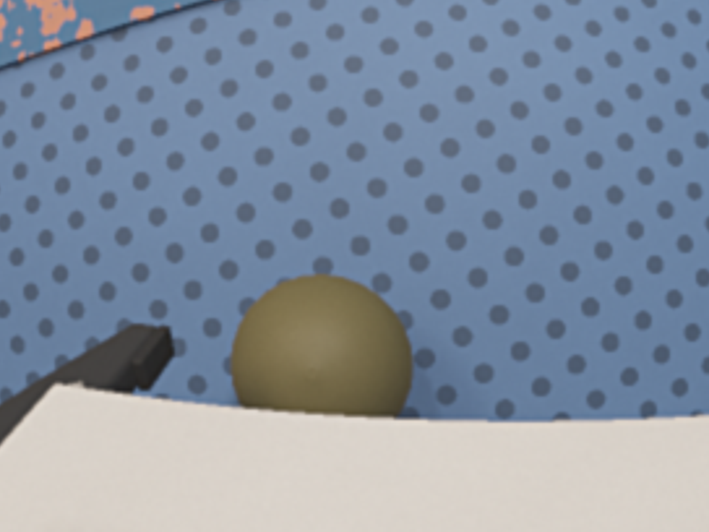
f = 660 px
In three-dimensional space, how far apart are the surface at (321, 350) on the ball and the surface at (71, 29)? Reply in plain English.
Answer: Estimated: 138mm.
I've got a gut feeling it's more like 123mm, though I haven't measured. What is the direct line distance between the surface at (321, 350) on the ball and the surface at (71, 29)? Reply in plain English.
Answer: Somewhere around 138mm.
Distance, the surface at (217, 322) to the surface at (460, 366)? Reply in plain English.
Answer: I get 70mm.
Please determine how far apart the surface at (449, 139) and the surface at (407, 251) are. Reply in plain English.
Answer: Around 35mm, point to point.
